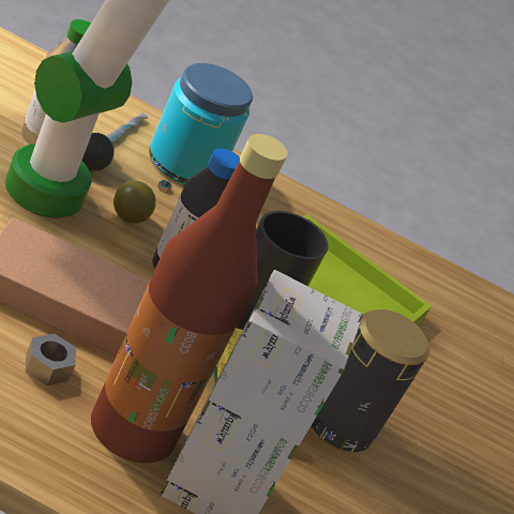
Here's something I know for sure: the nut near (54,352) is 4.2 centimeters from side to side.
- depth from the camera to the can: 112.2 centimeters
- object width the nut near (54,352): 4.2 centimeters
